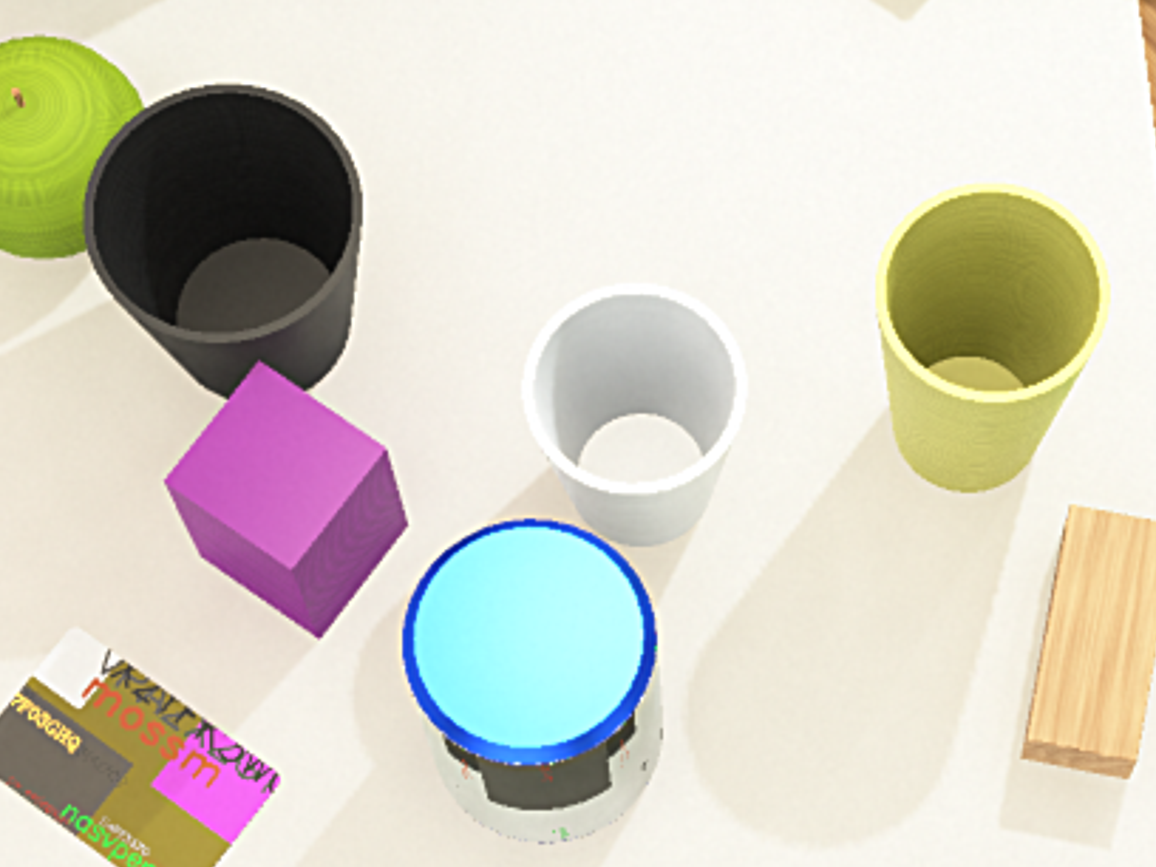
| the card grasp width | 5.3 cm |
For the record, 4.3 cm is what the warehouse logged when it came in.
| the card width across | 4.3 cm |
